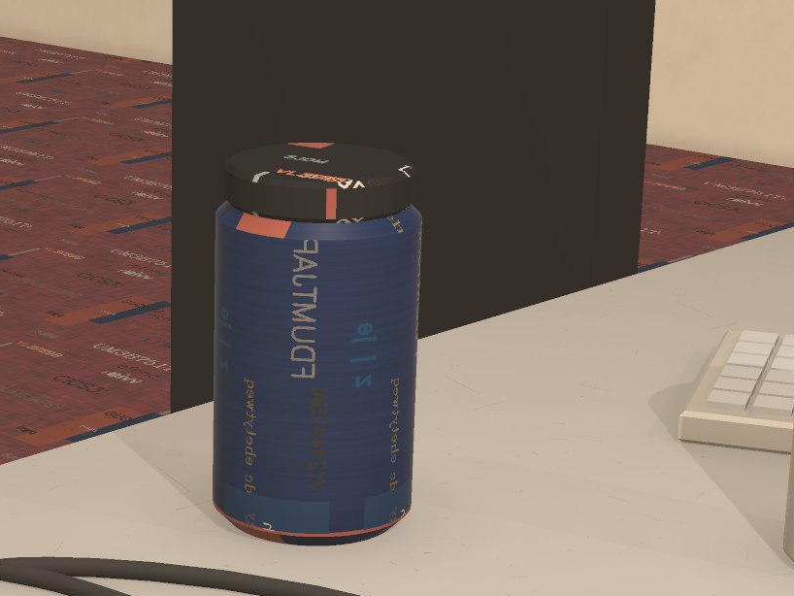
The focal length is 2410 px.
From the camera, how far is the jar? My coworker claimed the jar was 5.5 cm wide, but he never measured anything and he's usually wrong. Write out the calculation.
Real size ≈ 7.4 cm
Opposite edges: (215, 342), (417, 346)
Size in the image = sqrt((417 - 215)^2 + (346 - 342)^2) = 202 px
Distance from the camera = focal length * real size / size in the image = 2410 * 7.4 / 202 = 88.3 cm
